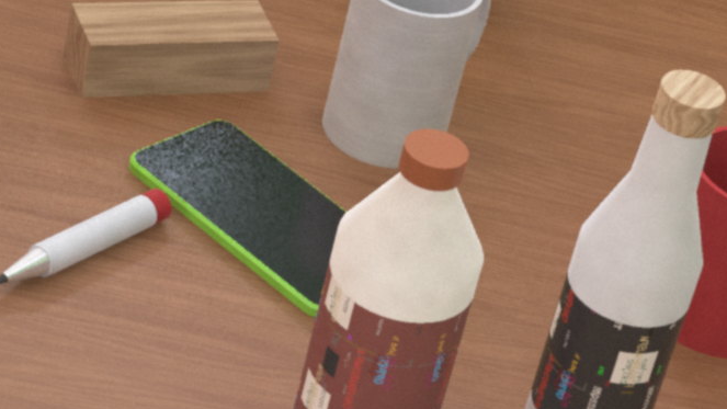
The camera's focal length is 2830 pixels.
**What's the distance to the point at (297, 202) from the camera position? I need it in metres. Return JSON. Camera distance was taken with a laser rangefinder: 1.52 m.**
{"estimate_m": 1.52}

